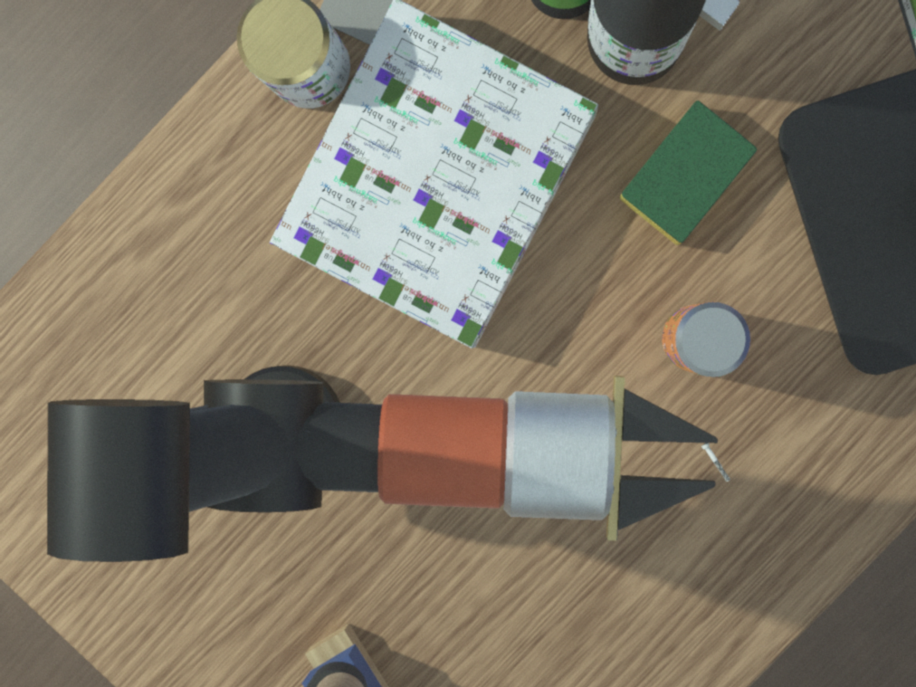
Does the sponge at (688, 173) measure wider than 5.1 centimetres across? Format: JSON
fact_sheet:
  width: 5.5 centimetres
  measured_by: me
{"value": true}
